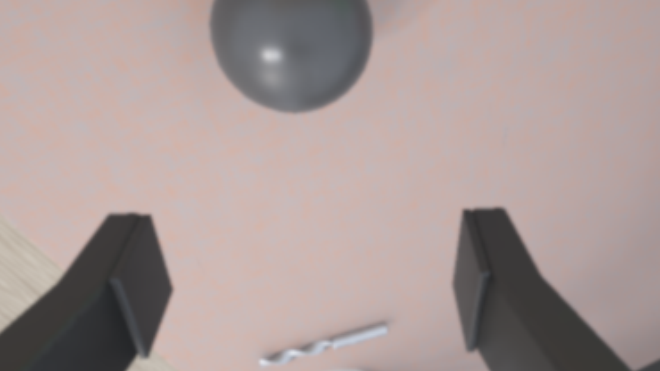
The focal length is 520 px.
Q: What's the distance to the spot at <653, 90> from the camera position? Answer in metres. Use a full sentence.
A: The camera is separated from the spot at <653, 90> by 0.366 meters.
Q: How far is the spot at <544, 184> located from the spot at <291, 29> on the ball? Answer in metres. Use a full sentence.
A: A string stretched from the spot at <291, 29> on the ball to the spot at <544, 184> would measure 0.289 meters.
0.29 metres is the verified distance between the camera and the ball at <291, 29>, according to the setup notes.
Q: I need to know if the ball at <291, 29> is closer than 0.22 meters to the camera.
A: No.
